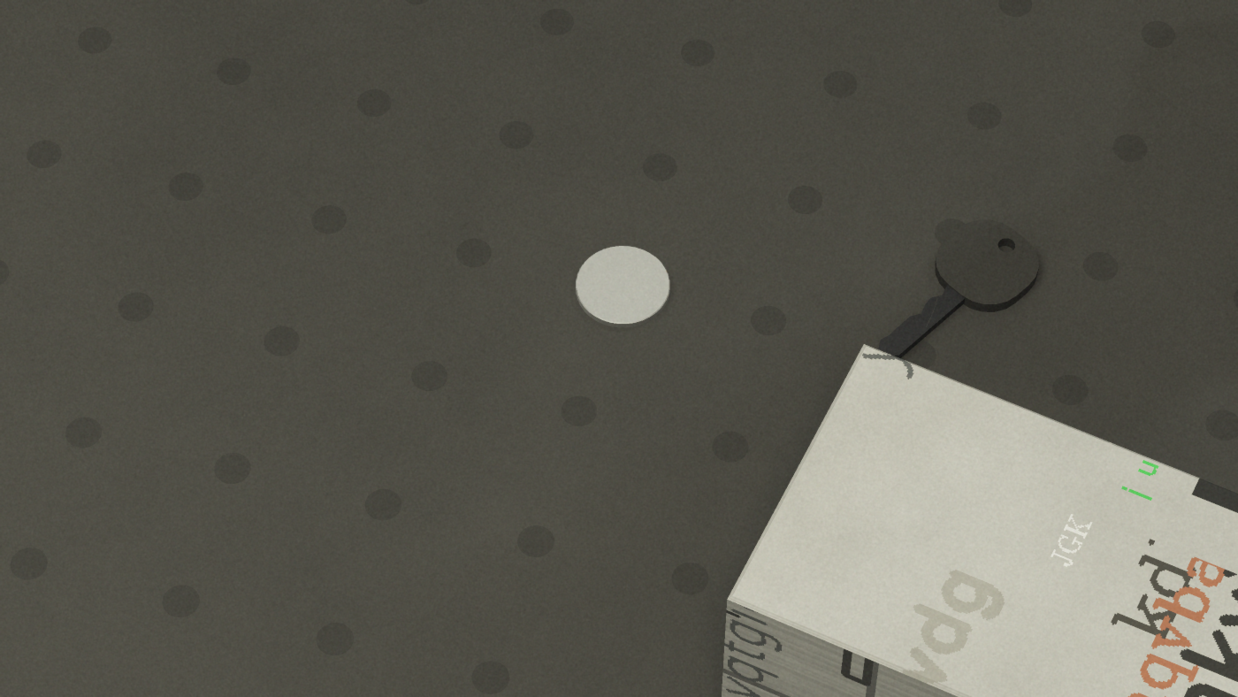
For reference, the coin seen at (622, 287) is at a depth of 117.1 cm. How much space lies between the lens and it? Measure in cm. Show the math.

Depth ≈ 117.1 cm (given)
Answer: 117.1 cm
